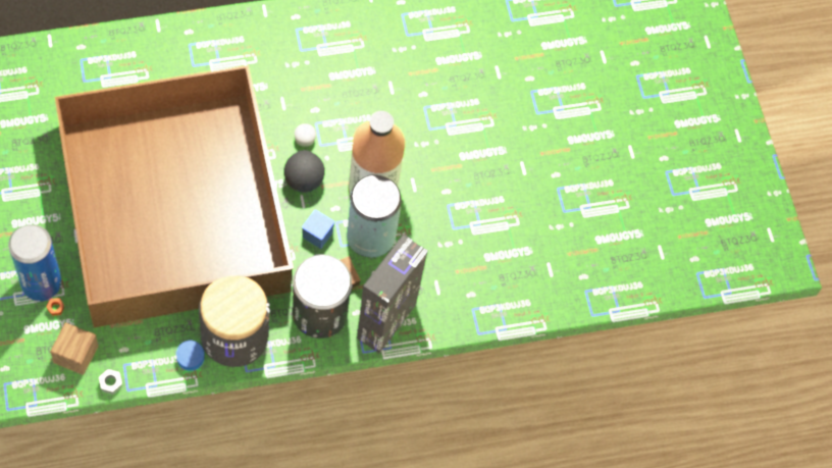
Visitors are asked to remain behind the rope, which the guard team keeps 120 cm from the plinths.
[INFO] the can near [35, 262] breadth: 5 cm
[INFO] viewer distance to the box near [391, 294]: 206 cm
